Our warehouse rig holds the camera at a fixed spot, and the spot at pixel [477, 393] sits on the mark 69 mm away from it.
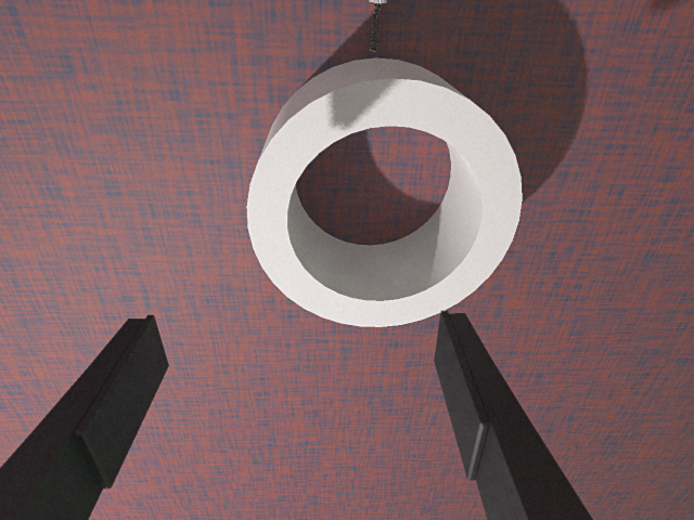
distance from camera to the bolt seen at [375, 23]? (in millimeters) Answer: Roughly 143 mm.
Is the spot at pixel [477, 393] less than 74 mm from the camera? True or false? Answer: True.
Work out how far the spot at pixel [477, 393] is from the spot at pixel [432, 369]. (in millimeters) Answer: Roughly 180 mm.
